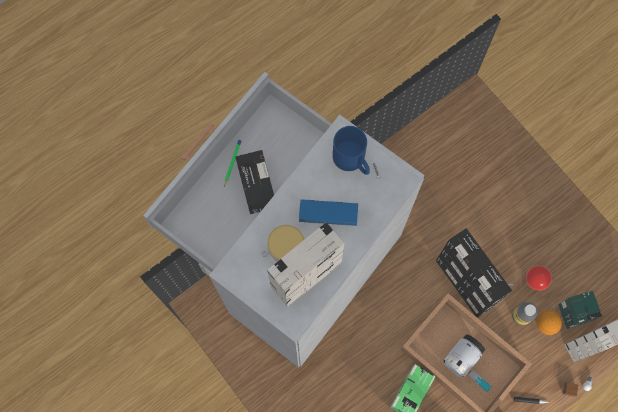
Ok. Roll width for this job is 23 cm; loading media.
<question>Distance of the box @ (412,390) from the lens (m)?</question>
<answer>About 2.55m</answer>
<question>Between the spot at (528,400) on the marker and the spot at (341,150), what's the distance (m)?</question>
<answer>About 0.96m</answer>
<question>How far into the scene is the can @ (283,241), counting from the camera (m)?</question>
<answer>About 2.11m</answer>
